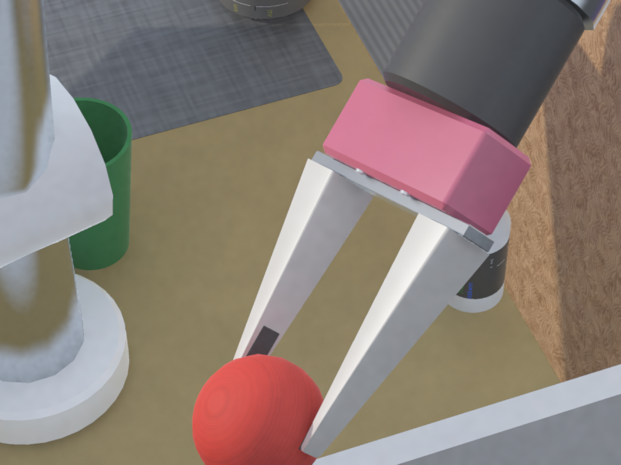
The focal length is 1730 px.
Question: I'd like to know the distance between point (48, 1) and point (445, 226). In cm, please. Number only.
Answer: 78.9

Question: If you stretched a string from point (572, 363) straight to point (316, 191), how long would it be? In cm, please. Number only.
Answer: 114.1

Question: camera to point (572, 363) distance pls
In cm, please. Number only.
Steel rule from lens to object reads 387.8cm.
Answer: 387.8

